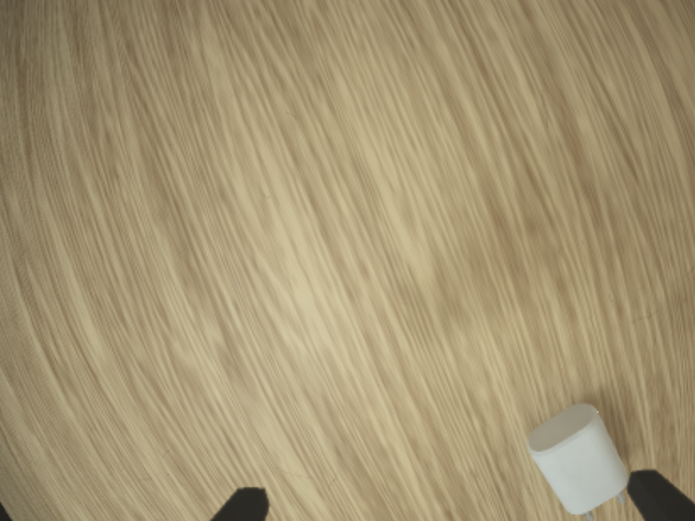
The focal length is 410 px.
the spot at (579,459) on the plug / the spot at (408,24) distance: 196 mm
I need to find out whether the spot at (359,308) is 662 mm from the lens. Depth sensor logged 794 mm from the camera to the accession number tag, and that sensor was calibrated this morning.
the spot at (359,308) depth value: 171 mm
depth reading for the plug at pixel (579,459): 136 mm
